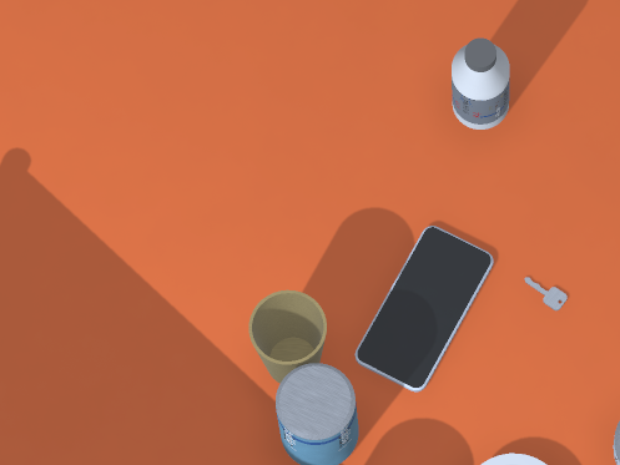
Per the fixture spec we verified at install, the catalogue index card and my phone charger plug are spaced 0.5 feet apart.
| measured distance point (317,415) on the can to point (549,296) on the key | 0.9 feet |
